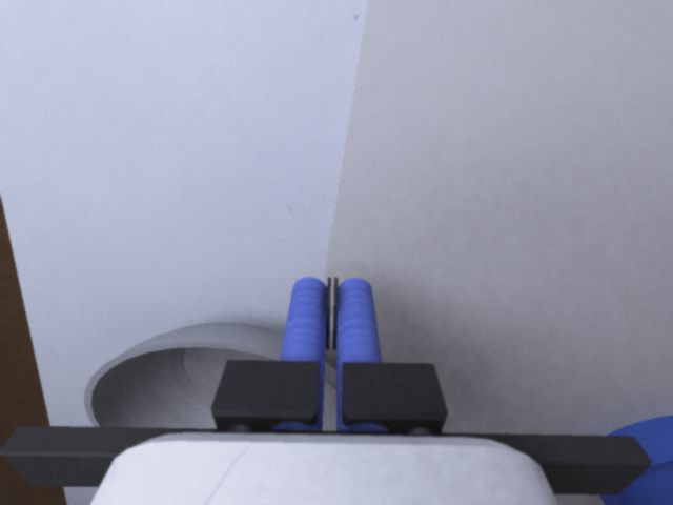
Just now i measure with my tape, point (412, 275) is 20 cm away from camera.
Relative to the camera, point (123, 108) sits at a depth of 15 cm.
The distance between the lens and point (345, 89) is 14 cm.
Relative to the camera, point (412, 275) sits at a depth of 20 cm.
